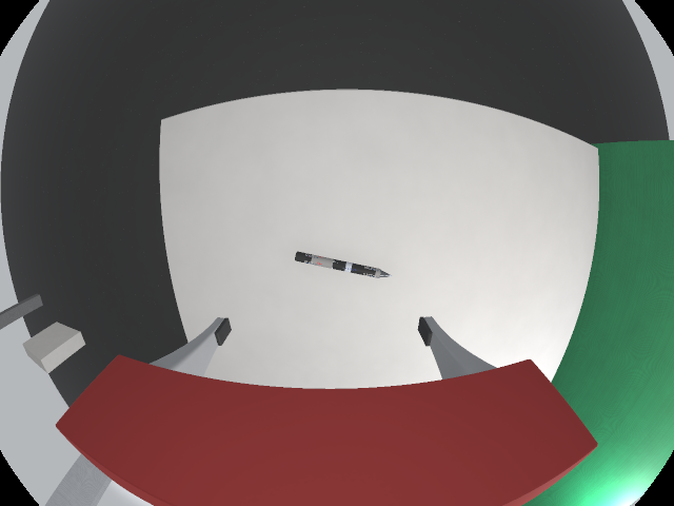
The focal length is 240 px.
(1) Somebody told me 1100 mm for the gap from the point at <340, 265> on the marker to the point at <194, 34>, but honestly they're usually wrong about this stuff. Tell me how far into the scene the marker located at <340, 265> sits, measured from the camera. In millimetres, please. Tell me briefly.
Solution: About 324 mm from the camera.
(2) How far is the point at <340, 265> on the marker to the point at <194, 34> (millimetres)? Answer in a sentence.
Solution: It comes to 1354 mm.
